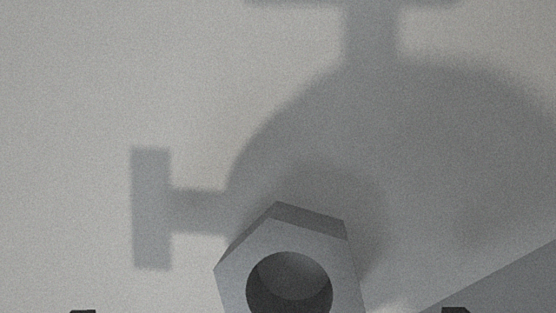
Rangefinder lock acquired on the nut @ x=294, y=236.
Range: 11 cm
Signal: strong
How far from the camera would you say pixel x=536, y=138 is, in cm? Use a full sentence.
Pixel x=536, y=138 is at a depth of 12 cm.
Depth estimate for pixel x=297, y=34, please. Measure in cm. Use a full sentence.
Pixel x=297, y=34 is at a depth of 12.4 cm.
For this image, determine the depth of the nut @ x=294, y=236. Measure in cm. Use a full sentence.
The depth of the nut @ x=294, y=236 is 11 cm.
